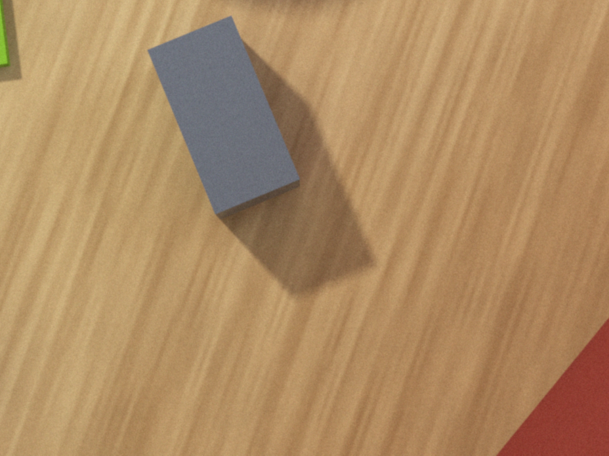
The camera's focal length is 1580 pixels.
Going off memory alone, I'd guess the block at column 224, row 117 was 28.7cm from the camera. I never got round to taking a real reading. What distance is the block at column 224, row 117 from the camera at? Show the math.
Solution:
Real span ≈ 2.1 cm
Endpoints: (182, 135), (266, 100)
Span in pixels = √((266 − 182)² + (135 − 100)²) = 91 px
Distance from the camera = focal length × real span / span in pixels = 1580 × 2.1 / 91 = 36.5 cm
